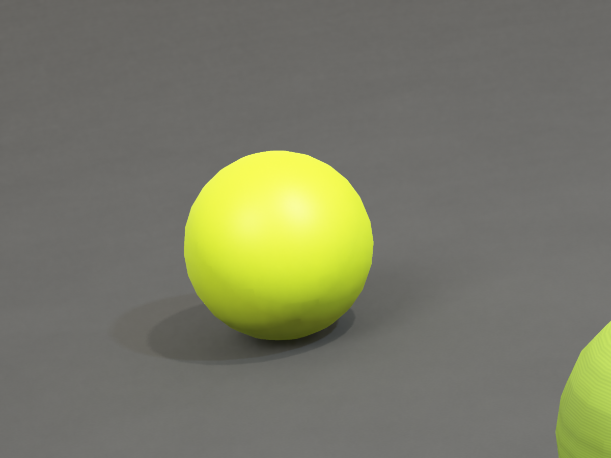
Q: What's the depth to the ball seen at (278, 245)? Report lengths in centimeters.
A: 49.6 cm.
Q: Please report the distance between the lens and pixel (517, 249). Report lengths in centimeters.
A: 59.1 cm.
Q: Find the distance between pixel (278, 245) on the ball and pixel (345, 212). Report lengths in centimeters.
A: 2.8 cm.
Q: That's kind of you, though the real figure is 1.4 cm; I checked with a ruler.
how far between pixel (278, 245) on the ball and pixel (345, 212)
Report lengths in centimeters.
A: 1.4 cm.
